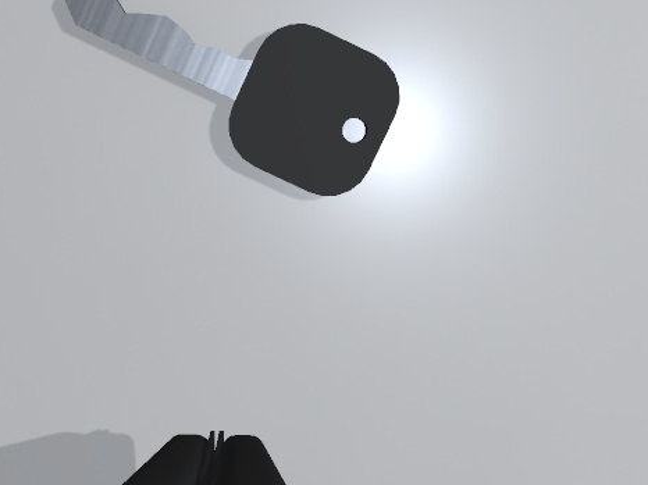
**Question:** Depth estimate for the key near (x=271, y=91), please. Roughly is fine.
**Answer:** 12 centimetres

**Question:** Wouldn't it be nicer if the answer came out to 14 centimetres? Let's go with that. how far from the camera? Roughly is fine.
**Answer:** 12 centimetres

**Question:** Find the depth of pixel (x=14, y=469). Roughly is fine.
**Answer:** 13 centimetres

